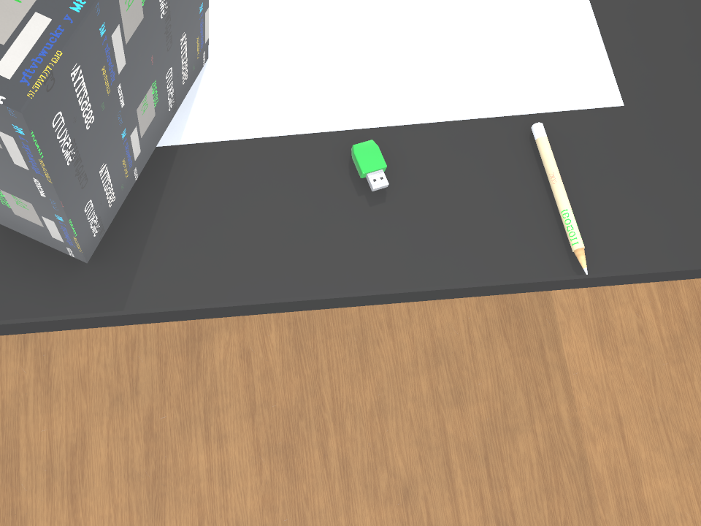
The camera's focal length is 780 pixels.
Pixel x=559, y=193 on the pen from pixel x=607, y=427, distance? 935 millimetres
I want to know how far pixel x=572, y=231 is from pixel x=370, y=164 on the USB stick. 148 millimetres
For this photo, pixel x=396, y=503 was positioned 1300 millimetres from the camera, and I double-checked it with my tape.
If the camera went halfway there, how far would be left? 650 millimetres
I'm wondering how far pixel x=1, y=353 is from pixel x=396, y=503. 696 millimetres
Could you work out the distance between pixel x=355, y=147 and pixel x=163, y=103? 135 millimetres
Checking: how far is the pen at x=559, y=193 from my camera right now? 566 millimetres
